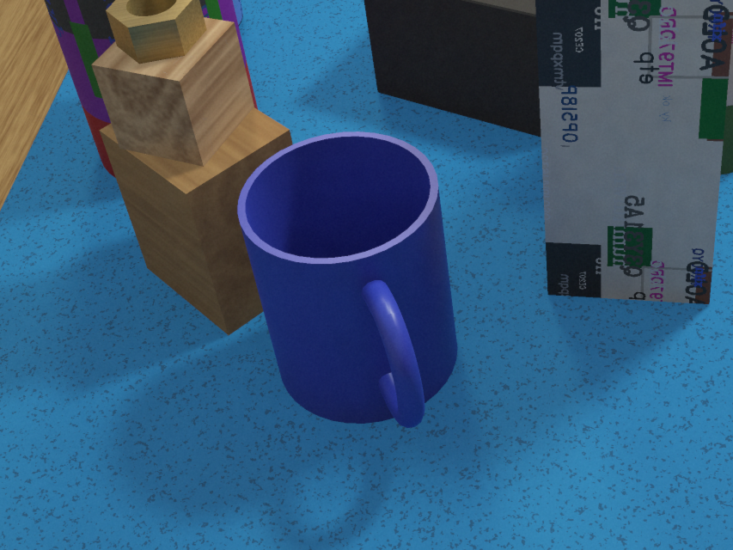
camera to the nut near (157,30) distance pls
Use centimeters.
About 47.9 cm from the camera.

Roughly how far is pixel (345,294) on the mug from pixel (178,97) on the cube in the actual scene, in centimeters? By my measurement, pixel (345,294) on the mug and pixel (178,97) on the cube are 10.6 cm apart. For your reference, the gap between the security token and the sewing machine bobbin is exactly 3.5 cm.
10.6 cm

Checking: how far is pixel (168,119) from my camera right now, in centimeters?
Depth: 49.7 cm.

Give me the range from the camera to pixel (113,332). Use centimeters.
56.5 cm.

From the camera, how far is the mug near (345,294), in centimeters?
The camera is 45.5 cm from the mug near (345,294).

